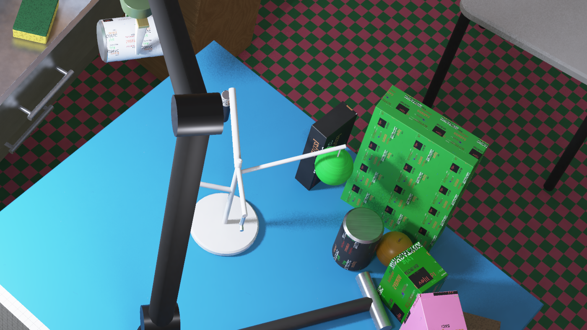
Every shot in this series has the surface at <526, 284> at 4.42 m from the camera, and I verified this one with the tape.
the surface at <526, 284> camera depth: 4.42 m
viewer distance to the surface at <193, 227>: 3.18 m
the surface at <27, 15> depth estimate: 3.55 m
